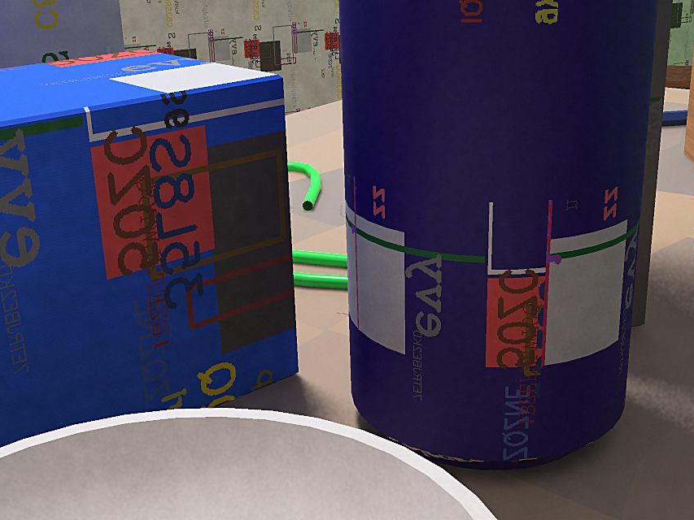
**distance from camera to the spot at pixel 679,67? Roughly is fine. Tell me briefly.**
72 inches.

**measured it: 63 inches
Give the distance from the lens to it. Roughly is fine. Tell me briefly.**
From what you told me, 63 inches.

